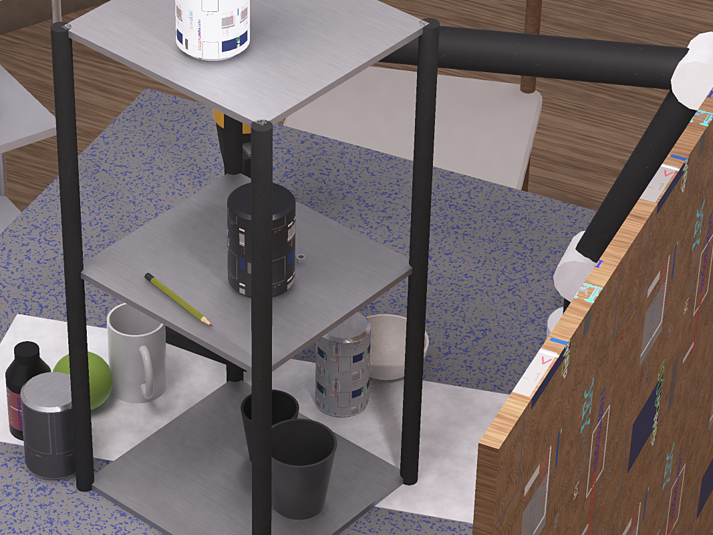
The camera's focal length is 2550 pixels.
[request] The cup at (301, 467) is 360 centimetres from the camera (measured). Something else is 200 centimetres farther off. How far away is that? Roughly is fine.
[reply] 560 centimetres
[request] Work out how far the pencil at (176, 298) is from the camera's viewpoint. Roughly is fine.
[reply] Around 345 centimetres
